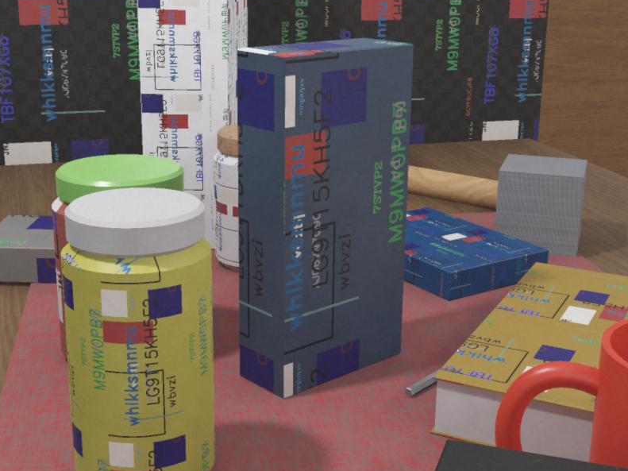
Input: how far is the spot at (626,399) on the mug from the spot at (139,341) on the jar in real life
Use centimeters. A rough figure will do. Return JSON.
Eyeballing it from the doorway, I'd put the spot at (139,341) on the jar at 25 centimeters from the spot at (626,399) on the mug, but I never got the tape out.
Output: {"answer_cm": 19}
